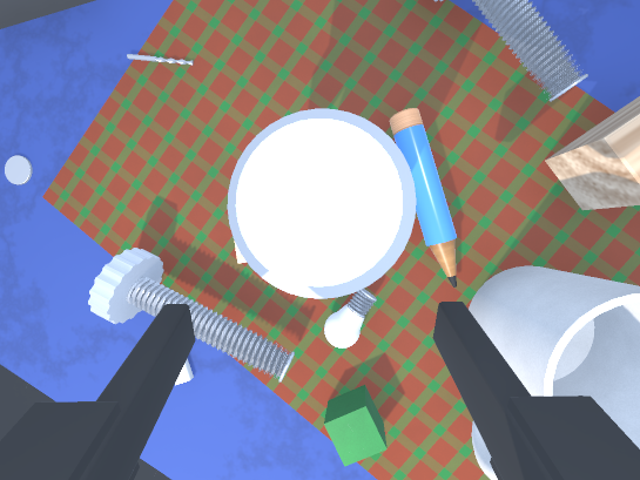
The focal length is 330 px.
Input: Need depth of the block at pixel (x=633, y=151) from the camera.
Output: 15.4 cm
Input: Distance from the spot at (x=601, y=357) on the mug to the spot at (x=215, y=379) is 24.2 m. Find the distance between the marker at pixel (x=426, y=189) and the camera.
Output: 19.7 cm
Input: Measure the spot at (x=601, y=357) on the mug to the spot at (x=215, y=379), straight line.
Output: That 24.2 m doesn't fit this picture. I'd estimate 24.2 cm.
